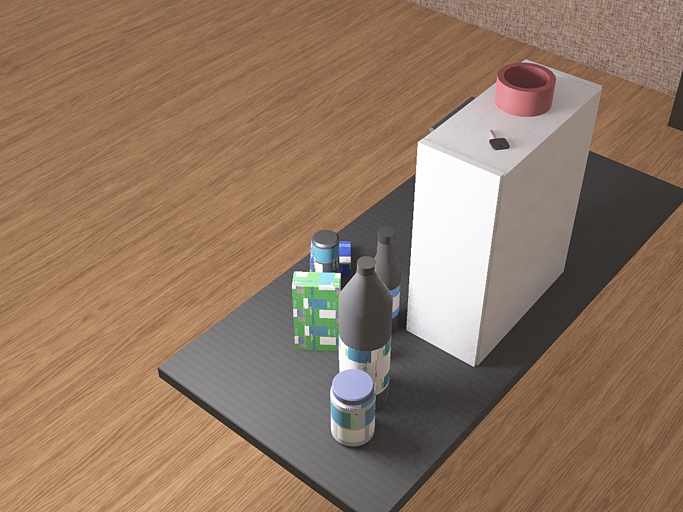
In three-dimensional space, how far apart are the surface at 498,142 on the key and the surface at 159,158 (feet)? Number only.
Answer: 8.3
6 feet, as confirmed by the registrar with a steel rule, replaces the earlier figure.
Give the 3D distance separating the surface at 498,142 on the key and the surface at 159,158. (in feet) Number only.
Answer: 6
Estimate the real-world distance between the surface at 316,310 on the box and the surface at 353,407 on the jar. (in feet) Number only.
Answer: 0.6
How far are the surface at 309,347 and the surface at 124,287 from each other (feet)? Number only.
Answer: 3.9
